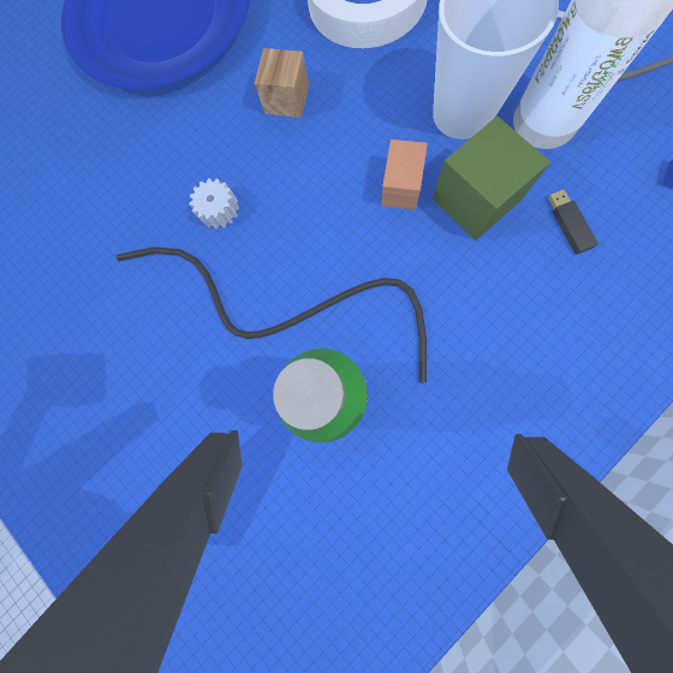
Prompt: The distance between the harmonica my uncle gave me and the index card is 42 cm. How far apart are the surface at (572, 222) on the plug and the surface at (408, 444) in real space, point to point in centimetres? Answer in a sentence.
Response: In the real scene, the surface at (572, 222) on the plug and the surface at (408, 444) are separated by 22 cm, point to point.

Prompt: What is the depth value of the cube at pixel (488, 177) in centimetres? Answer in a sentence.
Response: The distance between the lens and the cube at pixel (488, 177) is 25 cm.

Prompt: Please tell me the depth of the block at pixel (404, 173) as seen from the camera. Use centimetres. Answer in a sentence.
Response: The camera is separated from the block at pixel (404, 173) by 28 cm.

